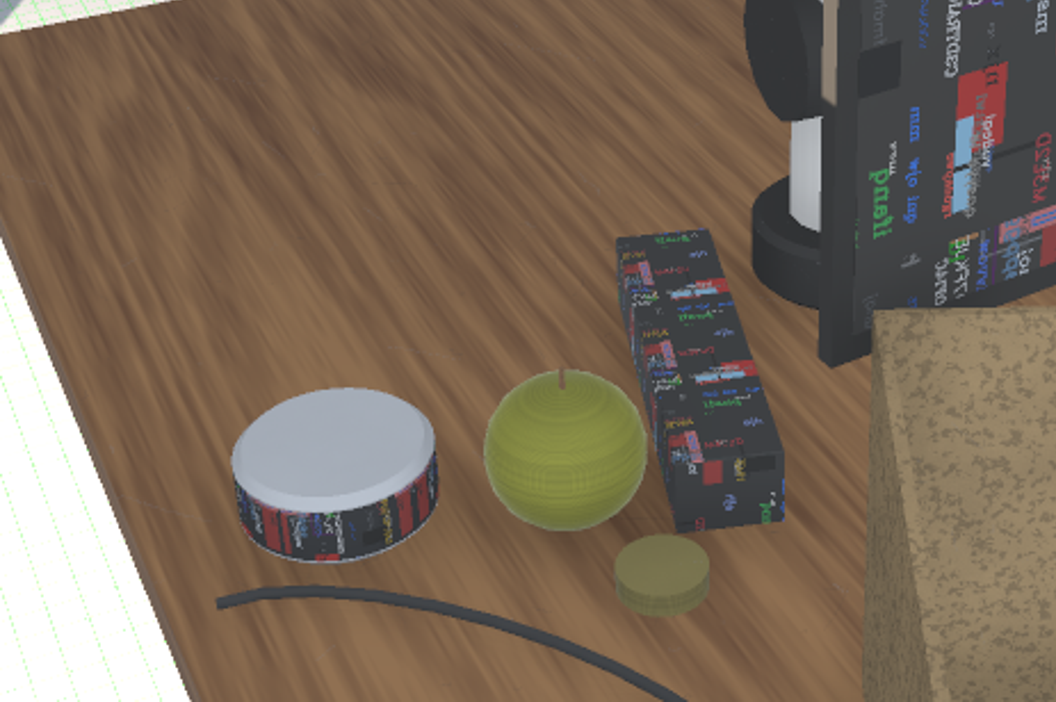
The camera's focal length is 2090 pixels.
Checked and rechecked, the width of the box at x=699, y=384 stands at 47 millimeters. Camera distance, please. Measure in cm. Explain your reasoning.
Actual size ≈ 4.7 cm (as stated)
Opposite edges: (642, 393), (752, 366)
Apparent size = sqrt((752 - 642)^2 + (393 - 366)^2) = 113 px
Distance from the camera = focal length * actual size / apparent size = 2090 * 4.7 / 113 = 86.9 cm
